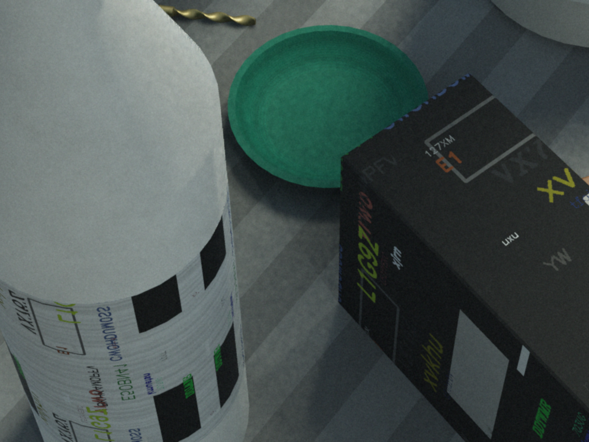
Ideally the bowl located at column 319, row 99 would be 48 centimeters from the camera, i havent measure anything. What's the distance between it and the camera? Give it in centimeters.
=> 62.4 centimeters
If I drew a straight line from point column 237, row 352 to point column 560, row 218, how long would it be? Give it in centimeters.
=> 11.3 centimeters
